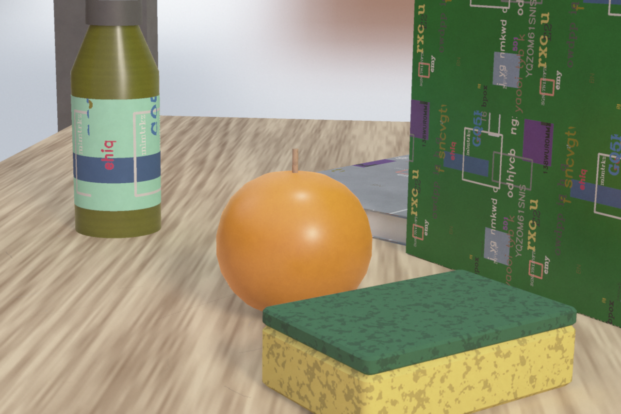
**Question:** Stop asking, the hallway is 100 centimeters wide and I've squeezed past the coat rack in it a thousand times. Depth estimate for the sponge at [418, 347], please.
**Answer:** ~35.4 centimeters

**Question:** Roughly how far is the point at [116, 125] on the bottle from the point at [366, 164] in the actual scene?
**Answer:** ~20.7 centimeters

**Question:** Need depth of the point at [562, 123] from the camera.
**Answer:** ~47.9 centimeters

